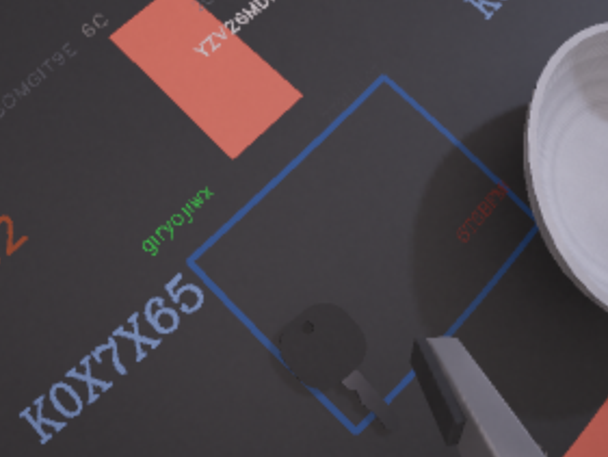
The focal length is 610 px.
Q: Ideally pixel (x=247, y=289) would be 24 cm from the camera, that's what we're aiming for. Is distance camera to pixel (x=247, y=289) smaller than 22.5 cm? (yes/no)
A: yes
